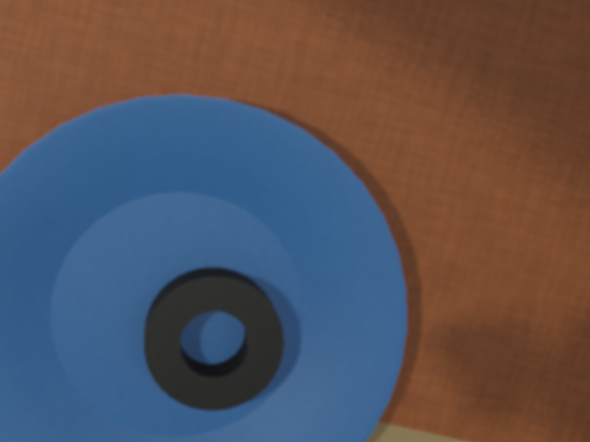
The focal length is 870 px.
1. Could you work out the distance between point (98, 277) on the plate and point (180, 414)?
approx. 8 centimeters
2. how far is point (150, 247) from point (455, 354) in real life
approx. 16.3 centimeters
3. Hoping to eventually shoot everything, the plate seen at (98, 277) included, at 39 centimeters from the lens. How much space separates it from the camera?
approx. 40.6 centimeters
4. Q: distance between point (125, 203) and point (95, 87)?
approx. 5.5 centimeters
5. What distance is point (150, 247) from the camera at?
approx. 40.8 centimeters
